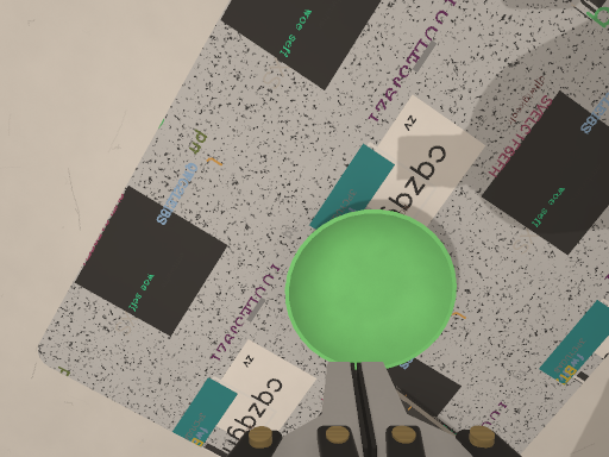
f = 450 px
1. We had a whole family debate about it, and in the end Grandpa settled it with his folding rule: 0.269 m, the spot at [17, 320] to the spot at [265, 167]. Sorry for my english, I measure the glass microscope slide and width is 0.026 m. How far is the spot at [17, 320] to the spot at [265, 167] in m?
0.269 m
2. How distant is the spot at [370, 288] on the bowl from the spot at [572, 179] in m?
0.196 m
